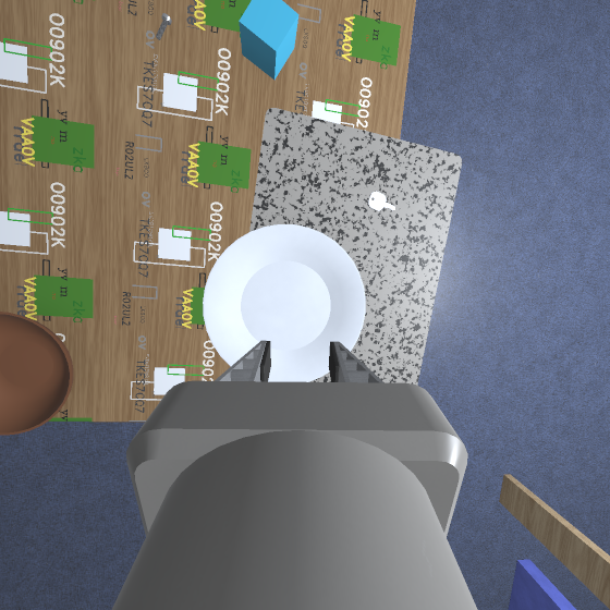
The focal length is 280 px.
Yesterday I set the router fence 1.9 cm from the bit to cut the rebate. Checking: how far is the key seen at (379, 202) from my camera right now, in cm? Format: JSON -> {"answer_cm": 43.3}
